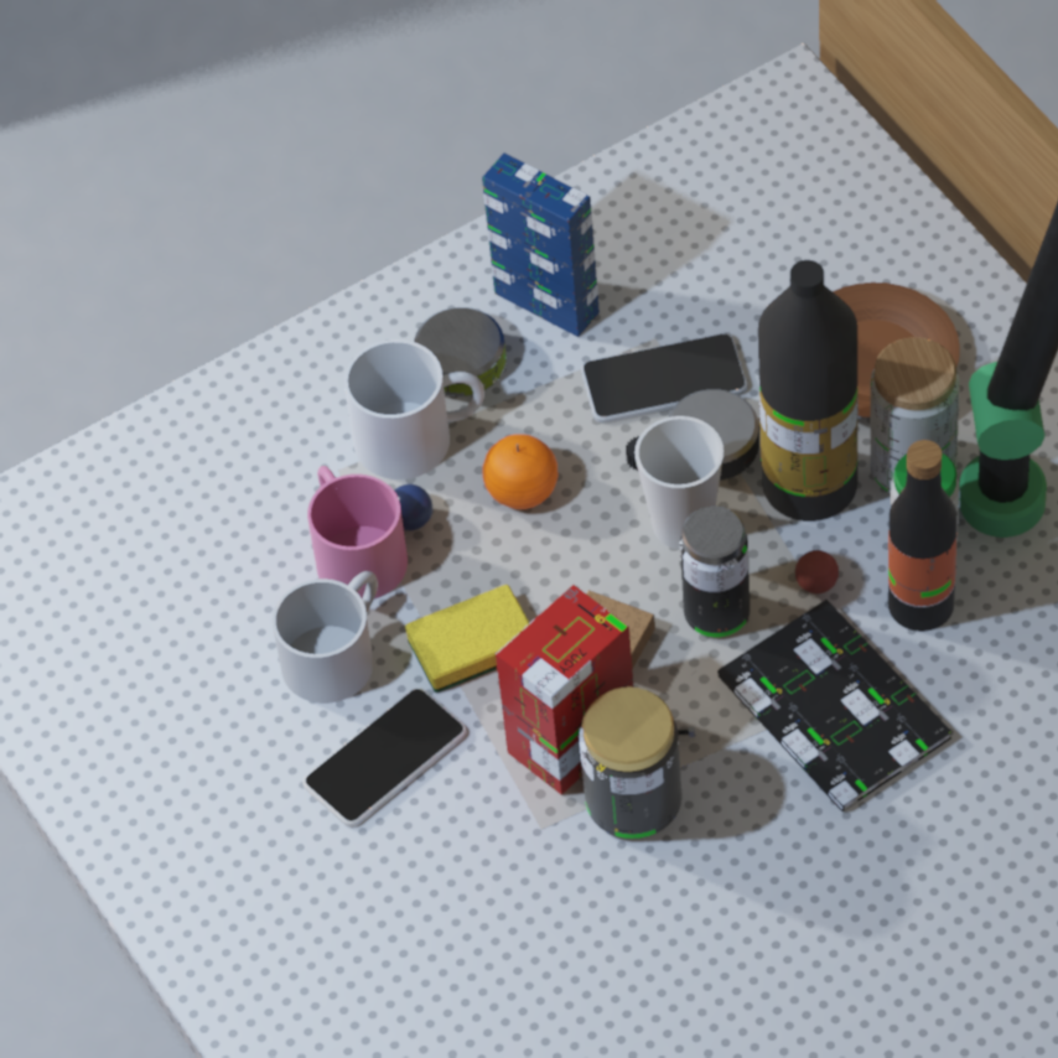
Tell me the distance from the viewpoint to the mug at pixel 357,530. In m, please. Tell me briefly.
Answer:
Along the camera's viewing axis, the mug at pixel 357,530 is 4.08 m out.
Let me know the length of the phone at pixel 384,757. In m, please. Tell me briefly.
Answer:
The span of the phone at pixel 384,757 along its longest direction is 0.14 m.
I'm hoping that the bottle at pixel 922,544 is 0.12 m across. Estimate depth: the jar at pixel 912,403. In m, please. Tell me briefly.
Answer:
Relative to the camera, the jar at pixel 912,403 sits at a depth of 3.97 m.
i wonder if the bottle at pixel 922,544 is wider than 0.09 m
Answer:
no
